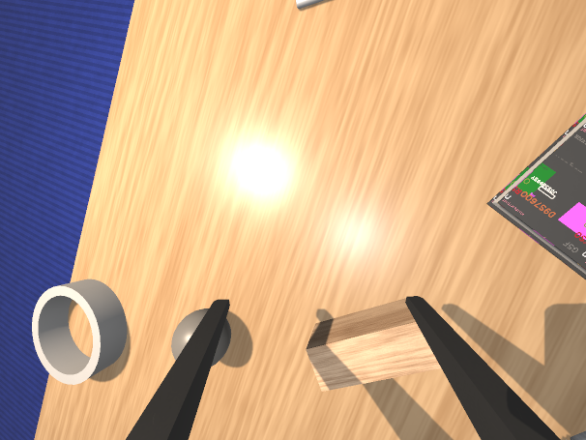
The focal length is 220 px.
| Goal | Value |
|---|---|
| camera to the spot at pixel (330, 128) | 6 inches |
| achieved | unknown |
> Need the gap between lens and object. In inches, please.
6.5 inches.
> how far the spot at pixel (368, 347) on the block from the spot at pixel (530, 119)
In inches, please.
6.6 inches.
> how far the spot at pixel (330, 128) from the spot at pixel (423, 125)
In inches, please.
2.4 inches.
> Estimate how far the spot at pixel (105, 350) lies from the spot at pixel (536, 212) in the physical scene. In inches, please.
13.5 inches.
